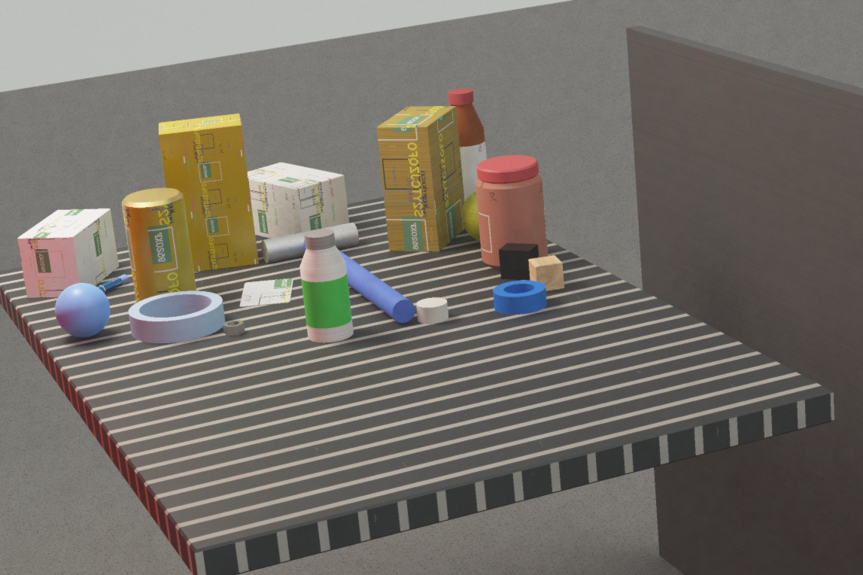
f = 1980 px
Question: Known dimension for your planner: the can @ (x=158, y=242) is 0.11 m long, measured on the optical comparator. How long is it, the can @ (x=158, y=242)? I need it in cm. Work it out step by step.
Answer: True span ≈ 11.0 cm (from the question)
So the length is 11.0 cm.
